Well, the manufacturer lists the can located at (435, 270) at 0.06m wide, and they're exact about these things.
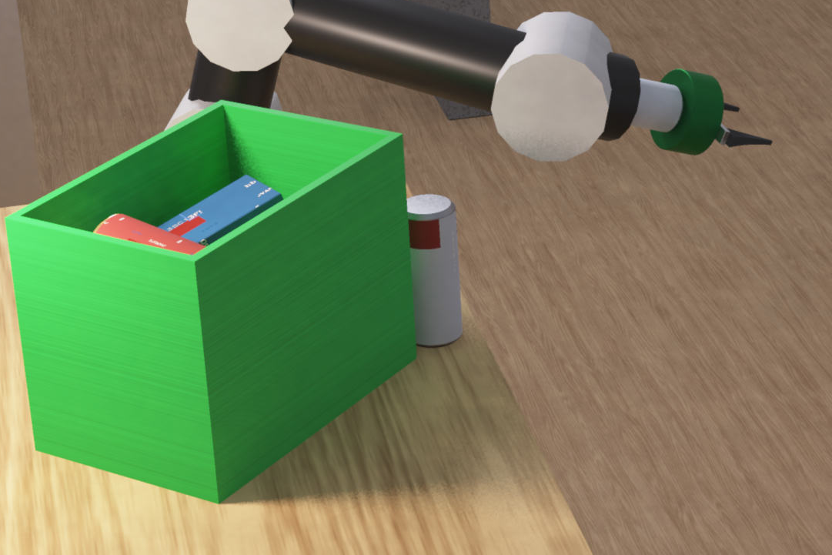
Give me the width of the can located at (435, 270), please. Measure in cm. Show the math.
True size ≈ 6.0 cm (given)
There's nothing to calculate: the width is 6.0 cm.
